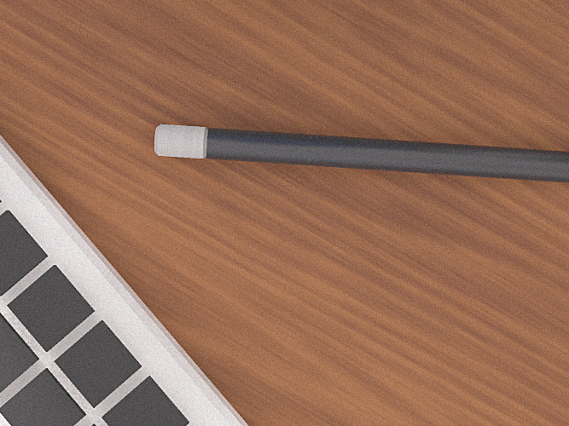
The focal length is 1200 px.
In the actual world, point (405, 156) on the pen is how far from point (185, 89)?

Point (405, 156) on the pen and point (185, 89) are 6.4 cm apart.

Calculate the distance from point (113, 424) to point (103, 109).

A straight line from point (113, 424) to point (103, 109) would be 8.5 cm long.

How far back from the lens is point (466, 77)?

The distance between the lens and point (466, 77) is 33 cm.

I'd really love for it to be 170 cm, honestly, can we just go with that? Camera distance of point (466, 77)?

Point (466, 77) sits 33 cm from the camera.

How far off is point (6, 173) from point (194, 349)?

The Euclidean distance from point (194, 349) to point (6, 173) measures 7 cm.

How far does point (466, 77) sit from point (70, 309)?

The vector from point (70, 309) to point (466, 77) has a length of 12.5 cm.

